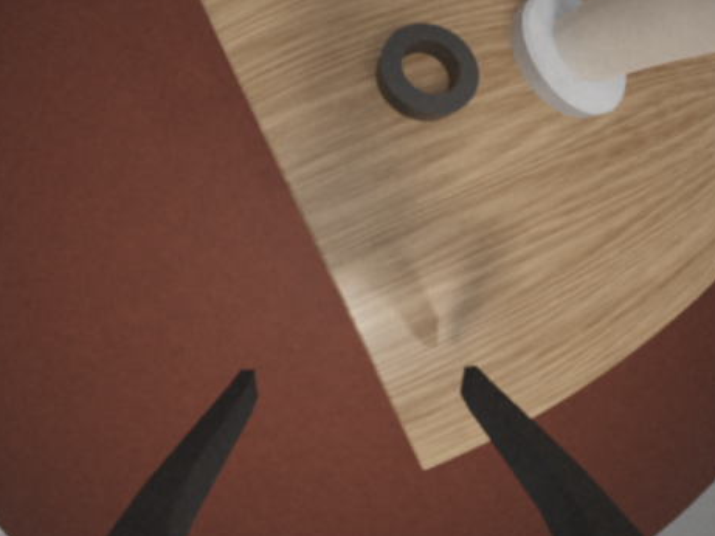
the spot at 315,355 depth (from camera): 117.9 cm.
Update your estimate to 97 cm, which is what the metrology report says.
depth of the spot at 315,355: 97 cm.
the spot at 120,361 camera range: 92.2 cm.
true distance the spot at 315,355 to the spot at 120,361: 65.3 cm.
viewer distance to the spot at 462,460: 110.6 cm.
